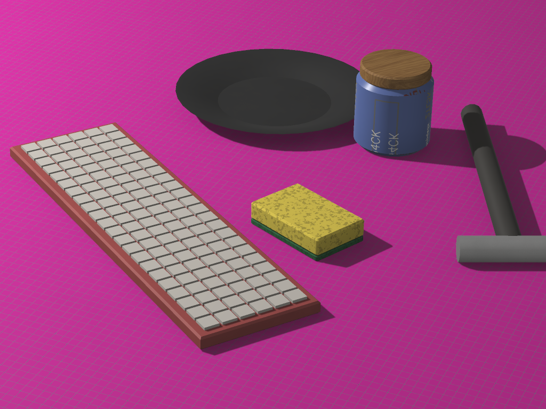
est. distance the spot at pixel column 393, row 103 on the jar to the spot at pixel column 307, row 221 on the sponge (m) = 0.2
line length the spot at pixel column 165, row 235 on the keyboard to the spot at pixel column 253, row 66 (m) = 0.4
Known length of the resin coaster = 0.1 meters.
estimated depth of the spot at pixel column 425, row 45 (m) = 2.2
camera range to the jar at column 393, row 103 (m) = 1.9
